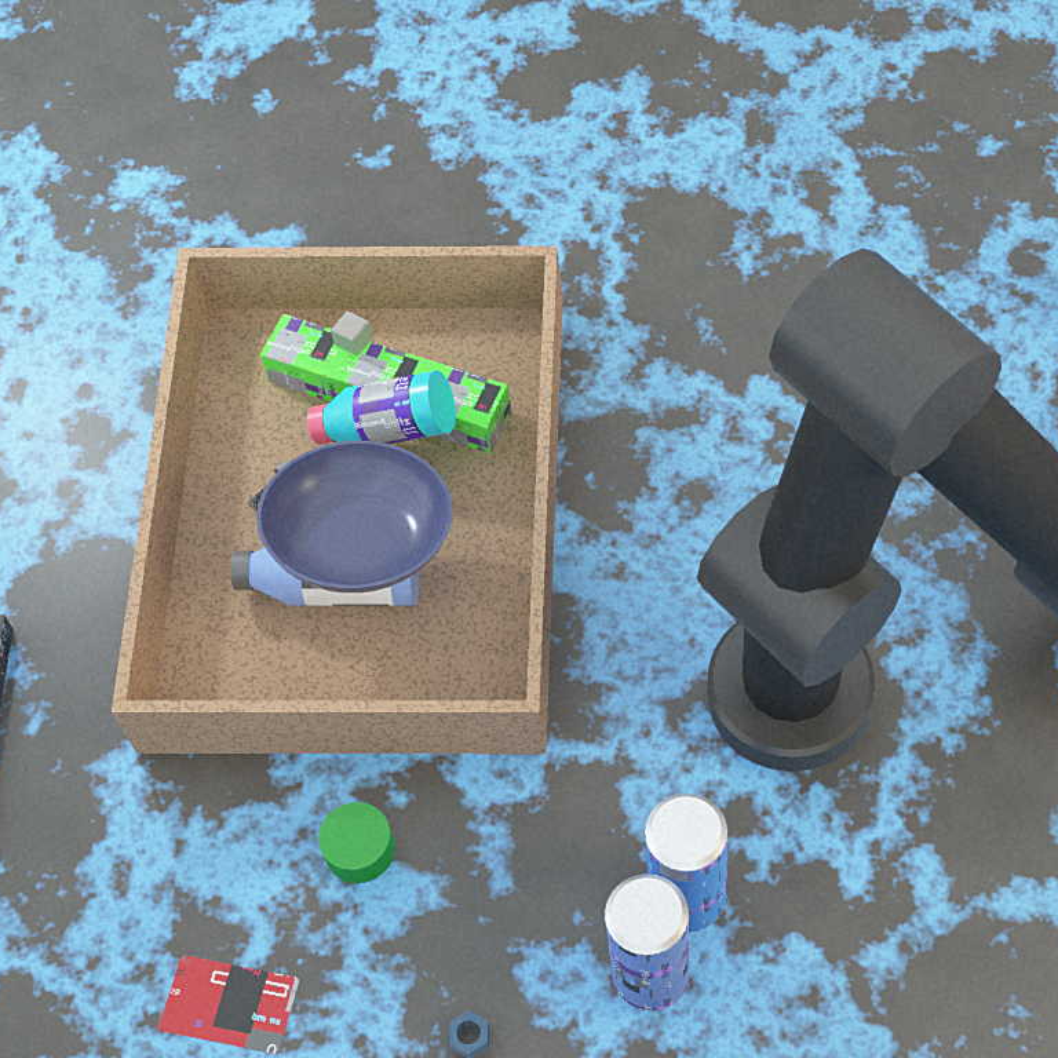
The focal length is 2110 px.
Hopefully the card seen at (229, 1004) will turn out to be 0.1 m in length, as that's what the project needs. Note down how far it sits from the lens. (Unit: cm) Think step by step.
True size ~ 8.5 cm
Opposite edges: (169, 992), (288, 1016)
Size in pixels = sqrt((288 - 169)**2 + (1016 - 992)**2) = 121 px
Depth = focal length * true size / size in pixels = 2110 * 8.5 / 121 = 148.2 cm
